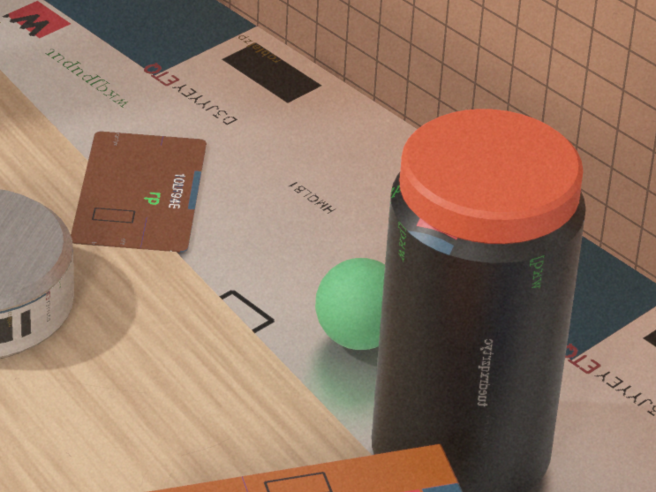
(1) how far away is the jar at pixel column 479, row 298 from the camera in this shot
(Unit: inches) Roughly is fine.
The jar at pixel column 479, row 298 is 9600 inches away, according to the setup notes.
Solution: 9600 inches can't be right. It looks like about 37 inches.
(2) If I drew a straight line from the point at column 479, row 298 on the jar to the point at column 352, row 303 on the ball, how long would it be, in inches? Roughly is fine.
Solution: 5 inches
